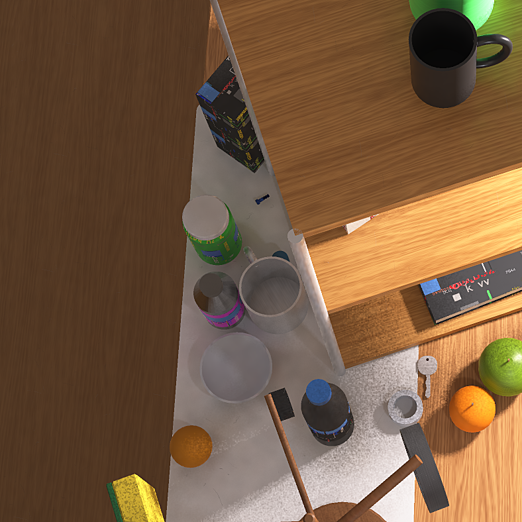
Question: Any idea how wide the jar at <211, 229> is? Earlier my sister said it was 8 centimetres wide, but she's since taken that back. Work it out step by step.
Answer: Depth ≈ 204.8 cm
Edge pixels: (190, 240), (233, 219)
Apparent span = √((233 − 190)² + (240 − 219)²) = 48 px
Focal length ≈ 1530 px
Real span = depth × apparent span / focal length = 204.8 × 48 / 1530 = 6.4 cm
